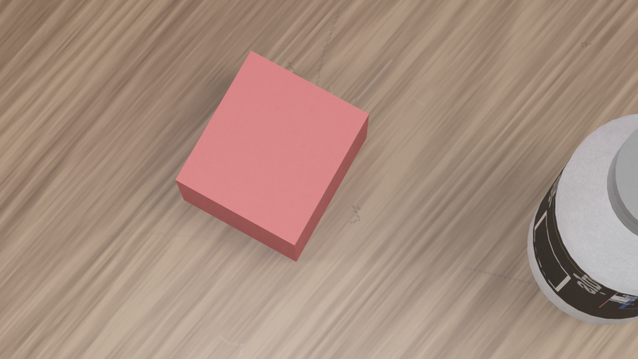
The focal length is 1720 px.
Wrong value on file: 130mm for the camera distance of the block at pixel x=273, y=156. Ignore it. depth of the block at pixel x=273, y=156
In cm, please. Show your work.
Real size ≈ 4.4 cm
Edges: (210, 120), (336, 190)
Apparent size = √((336 − 210)² + (190 − 120)²) = 144 px
Distance = focal length × real size / apparent size = 1720 × 4.4 / 144 = 52.6 cm
